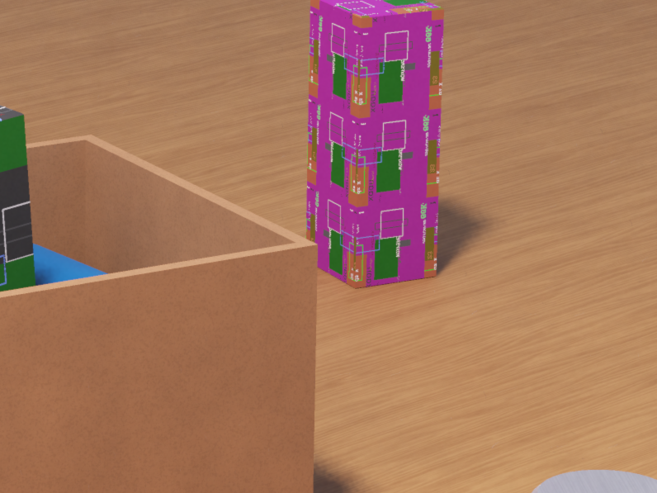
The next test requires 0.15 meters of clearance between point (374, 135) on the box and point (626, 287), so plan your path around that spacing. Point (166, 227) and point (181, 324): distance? 0.17 meters
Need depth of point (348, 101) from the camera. 2.42 meters
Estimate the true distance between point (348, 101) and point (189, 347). 0.51 meters
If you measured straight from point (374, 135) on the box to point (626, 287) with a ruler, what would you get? 0.21 meters
